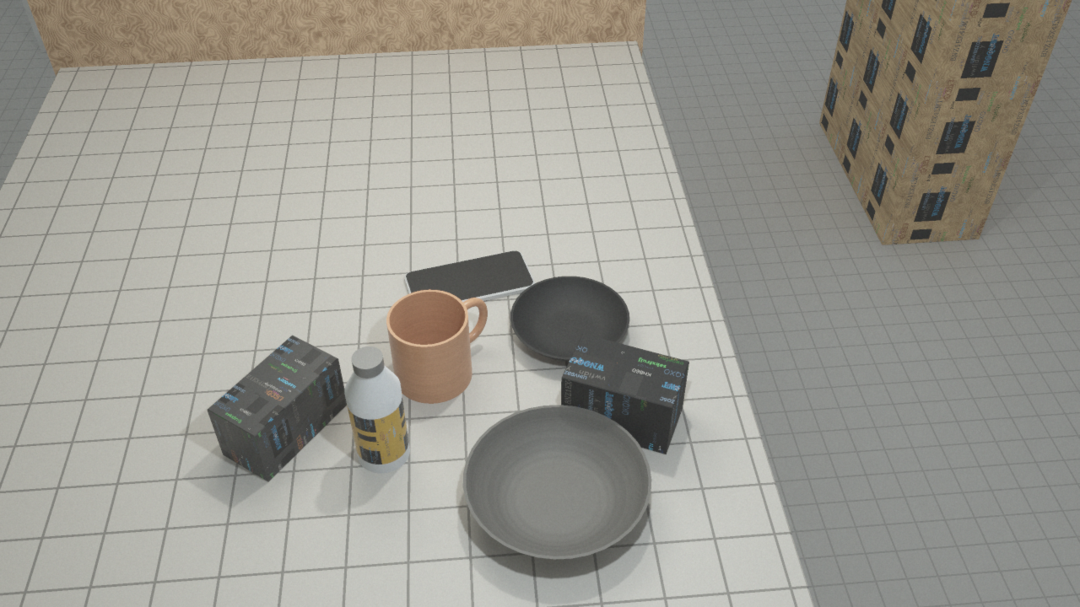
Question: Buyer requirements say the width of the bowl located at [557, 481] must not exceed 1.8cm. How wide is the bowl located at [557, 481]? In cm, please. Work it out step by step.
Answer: Depth ≈ 99.3 cm
Edge pixels: (463, 482), (650, 482)
Apparent size = 650 - 463 = 187 px
Focal length ≈ 1010 px
Real size = depth * apparent size / focal length = 99.3 * 187 / 1010 = 18.4 cm
